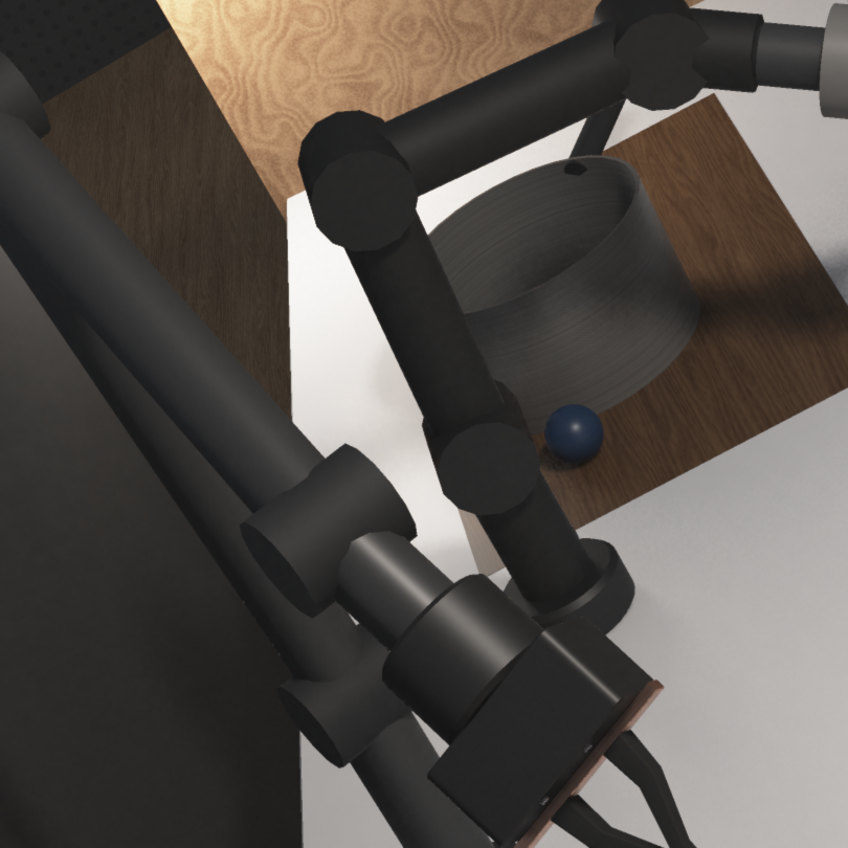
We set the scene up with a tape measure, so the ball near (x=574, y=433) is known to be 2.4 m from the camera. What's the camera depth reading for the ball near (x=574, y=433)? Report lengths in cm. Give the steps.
Depth: about 240.0 cm, as given
So the depth is 240.0 cm.
